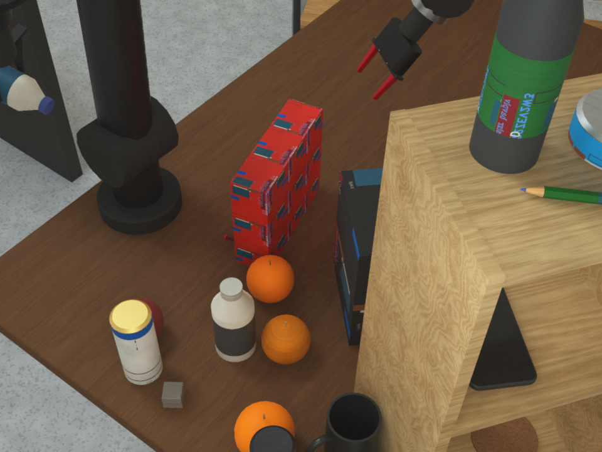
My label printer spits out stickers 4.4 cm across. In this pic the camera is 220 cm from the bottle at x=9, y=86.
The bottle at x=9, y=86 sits 220 cm from the camera.
